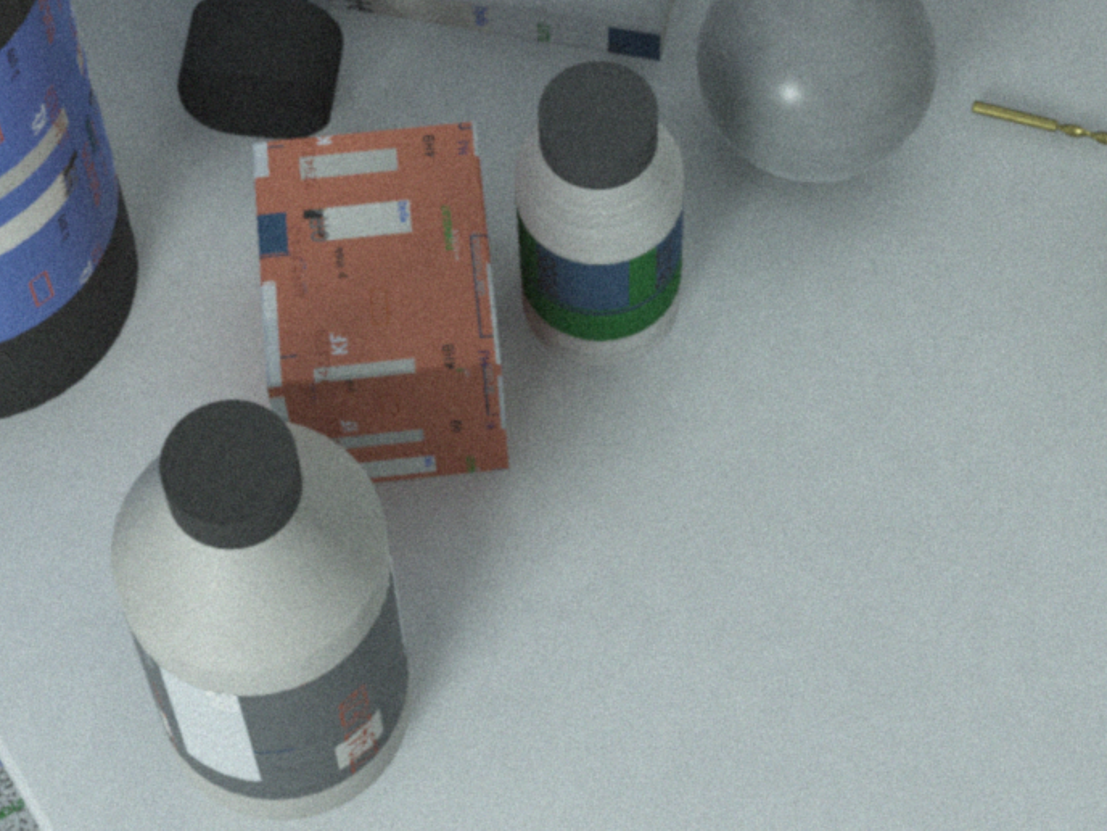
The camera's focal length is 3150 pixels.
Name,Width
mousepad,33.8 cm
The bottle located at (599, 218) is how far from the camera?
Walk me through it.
True size ≈ 4.2 cm
Endpoints: (517, 214), (683, 214)
Size in pixels = 683 - 517 = 166 px
Distance from the camera = focal length × true size / size in pixels = 3150 × 4.2 / 166 = 79.7 cm
